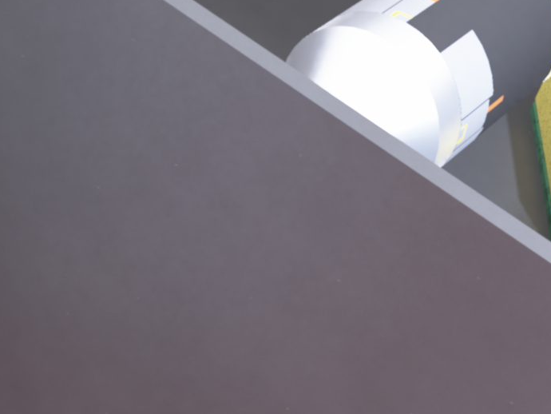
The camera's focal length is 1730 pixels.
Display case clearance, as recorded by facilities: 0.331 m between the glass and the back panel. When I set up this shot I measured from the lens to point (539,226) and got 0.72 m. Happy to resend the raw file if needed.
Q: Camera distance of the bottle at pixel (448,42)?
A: The depth is 0.608 m.
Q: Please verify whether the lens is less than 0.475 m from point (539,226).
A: no
